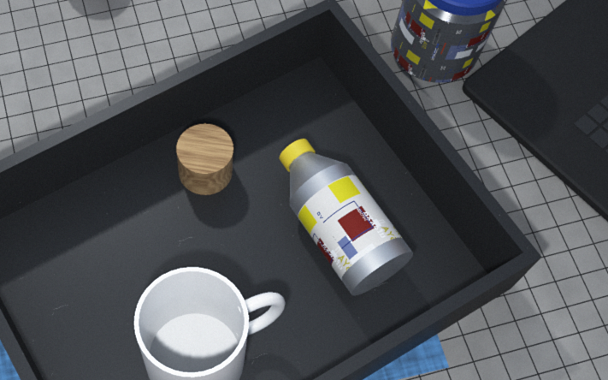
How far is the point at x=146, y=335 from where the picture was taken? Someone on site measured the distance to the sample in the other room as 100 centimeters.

64.6 centimeters

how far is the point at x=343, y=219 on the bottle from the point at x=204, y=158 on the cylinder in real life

13.5 centimeters

